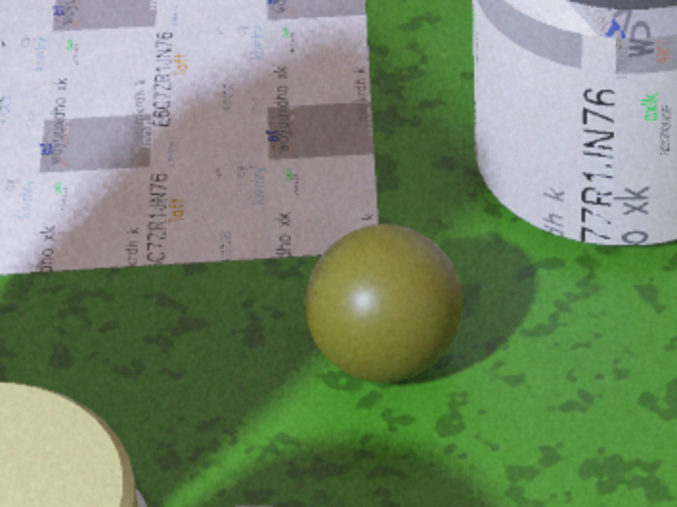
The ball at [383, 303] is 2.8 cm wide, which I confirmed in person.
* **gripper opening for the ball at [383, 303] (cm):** 2.8
